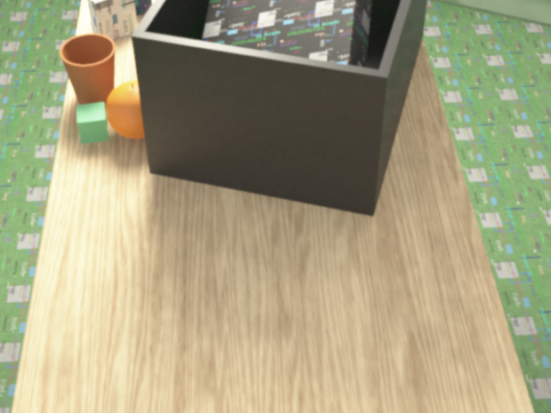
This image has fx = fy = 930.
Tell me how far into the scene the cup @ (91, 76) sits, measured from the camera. 126.6 centimetres
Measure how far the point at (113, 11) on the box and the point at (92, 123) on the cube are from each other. 24.1 centimetres
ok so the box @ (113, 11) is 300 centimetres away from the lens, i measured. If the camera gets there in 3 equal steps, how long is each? 100 centimetres
